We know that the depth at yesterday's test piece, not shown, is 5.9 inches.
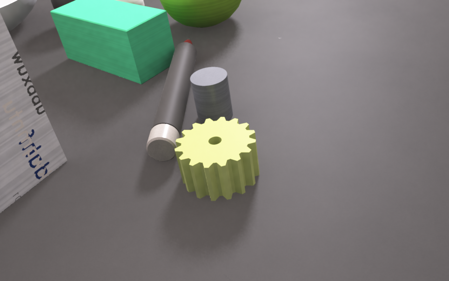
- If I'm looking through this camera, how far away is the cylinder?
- 10.4 inches
